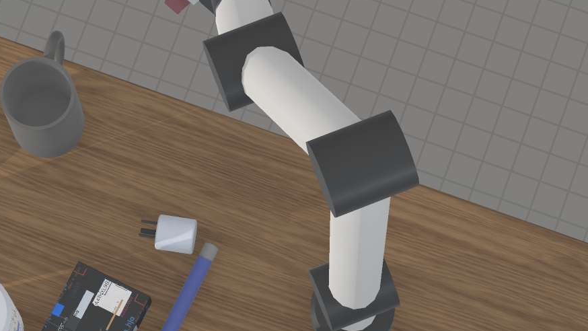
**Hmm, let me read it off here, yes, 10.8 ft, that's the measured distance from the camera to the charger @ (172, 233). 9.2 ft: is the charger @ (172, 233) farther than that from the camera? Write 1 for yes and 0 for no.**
1

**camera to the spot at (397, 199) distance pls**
approx. 11 ft

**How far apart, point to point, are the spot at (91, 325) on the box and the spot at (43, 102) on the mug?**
approx. 0.9 ft

